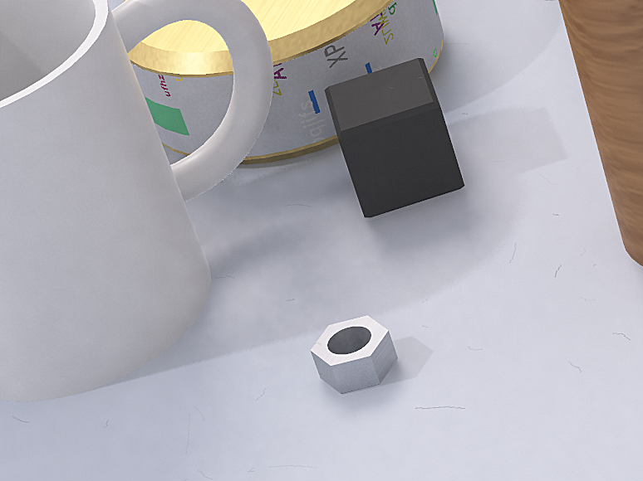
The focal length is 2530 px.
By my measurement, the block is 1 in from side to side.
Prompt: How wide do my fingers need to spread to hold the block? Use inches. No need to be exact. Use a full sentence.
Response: The width of the block is 1 in.

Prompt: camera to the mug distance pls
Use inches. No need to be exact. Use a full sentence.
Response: Relative to the camera, the mug sits at a depth of 22 in.

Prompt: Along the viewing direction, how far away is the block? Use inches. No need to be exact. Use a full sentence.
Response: Along the camera's viewing axis, the block is 24 in out.

